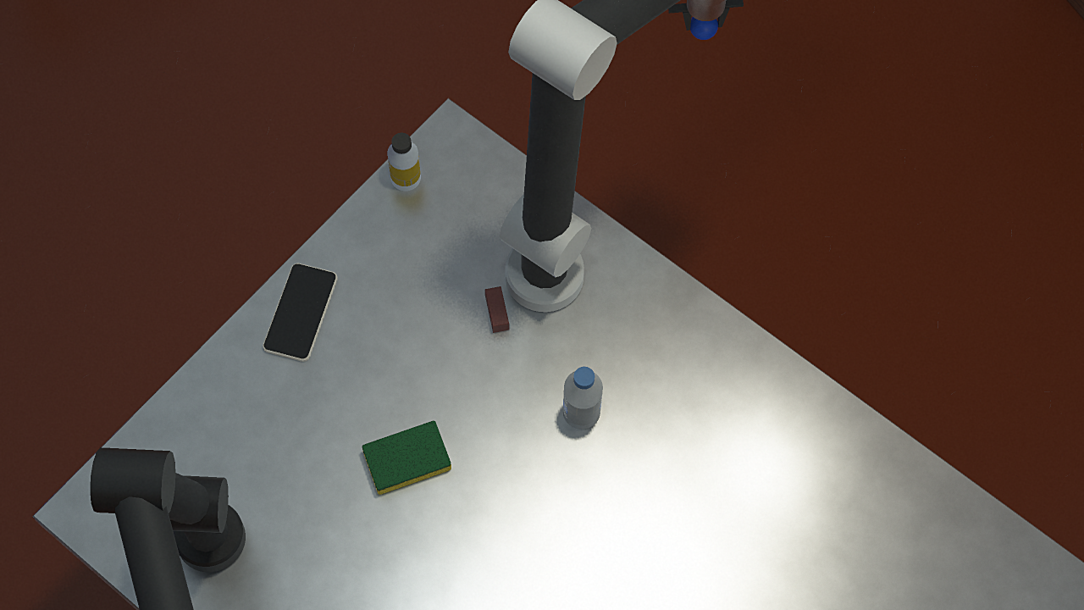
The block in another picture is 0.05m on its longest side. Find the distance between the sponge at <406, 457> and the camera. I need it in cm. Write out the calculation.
Physical size ≈ 11.2 cm
Edge pixels: (370, 470), (443, 444)
Size in the image = sqrt((443 - 370)^2 + (470 - 444)^2) = 77 px
Focal length ≈ 1820 px
Depth = focal length * physical size / size in the image = 1820 * 11.2 / 77 = 264.7 cm
